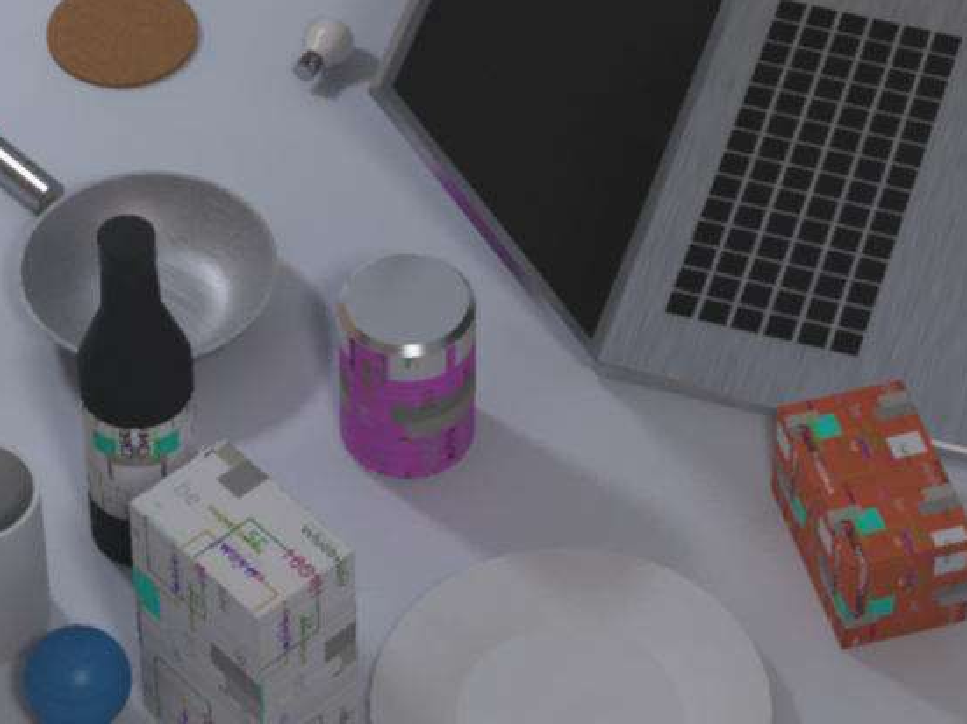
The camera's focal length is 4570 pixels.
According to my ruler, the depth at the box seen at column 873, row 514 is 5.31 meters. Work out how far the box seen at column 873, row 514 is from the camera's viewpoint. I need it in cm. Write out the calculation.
Depth = 531.0 cm, as given
No estimate is needed, so the answer is 531.0 cm.
